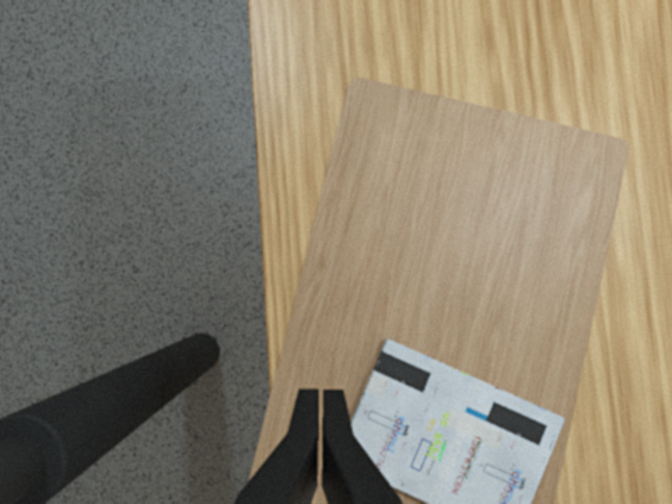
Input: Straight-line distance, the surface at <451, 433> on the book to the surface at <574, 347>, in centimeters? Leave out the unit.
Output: 14.5
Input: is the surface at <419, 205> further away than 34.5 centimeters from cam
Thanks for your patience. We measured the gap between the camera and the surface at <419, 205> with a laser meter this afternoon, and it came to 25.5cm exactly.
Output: no
